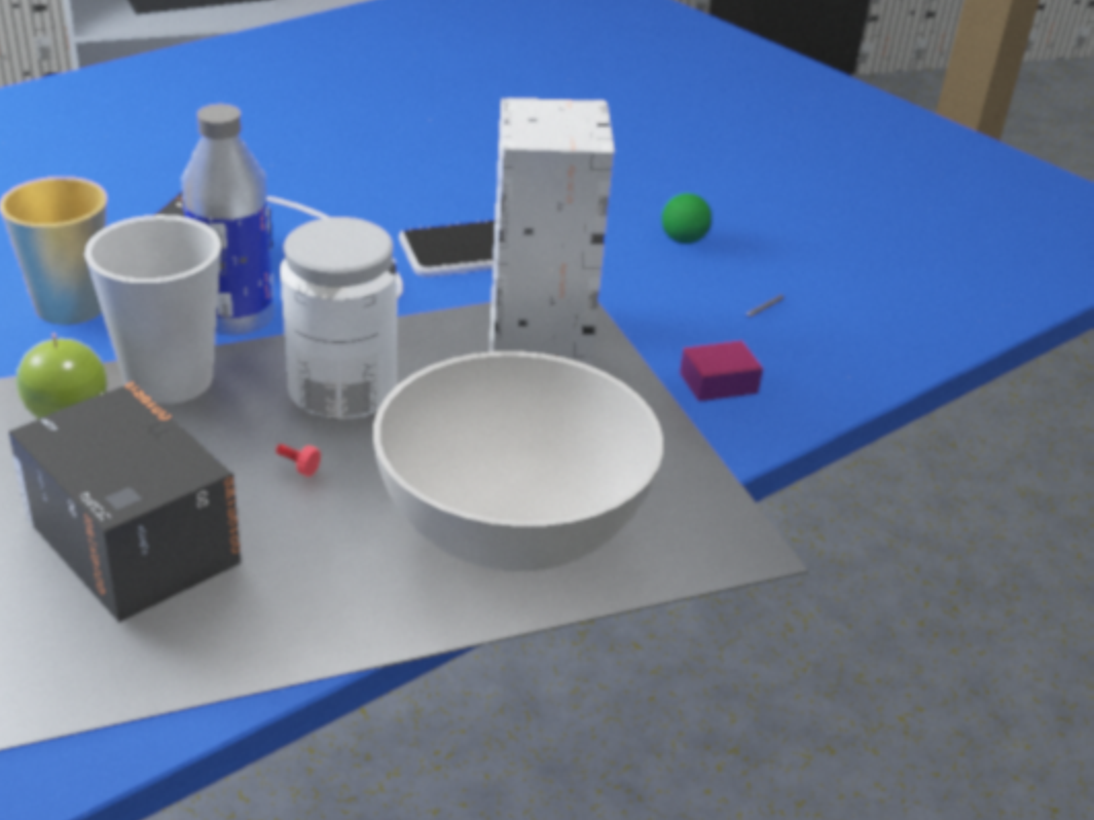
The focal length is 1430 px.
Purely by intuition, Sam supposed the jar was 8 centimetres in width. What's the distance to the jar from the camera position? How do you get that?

Physical span ≈ 7.4 cm
Edge pixels: (284, 318), (395, 318)
Apparent span = 395 − 284 = 111 px
Depth = focal length × physical span / apparent span = 1430 × 7.4 / 111 = 95.3 cm
